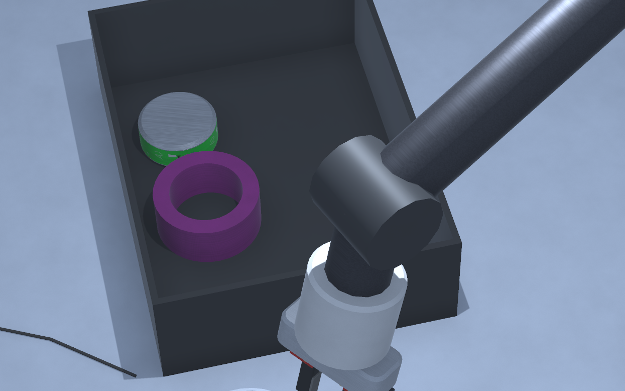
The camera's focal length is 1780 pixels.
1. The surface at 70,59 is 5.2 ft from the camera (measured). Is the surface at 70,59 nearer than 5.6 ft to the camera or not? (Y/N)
Y.
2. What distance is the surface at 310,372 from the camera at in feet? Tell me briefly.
3.5 ft.
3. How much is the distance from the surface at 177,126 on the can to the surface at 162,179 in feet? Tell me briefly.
It comes to 0.2 ft.
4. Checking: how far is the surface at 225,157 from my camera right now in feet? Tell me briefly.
It's 4.8 ft away.
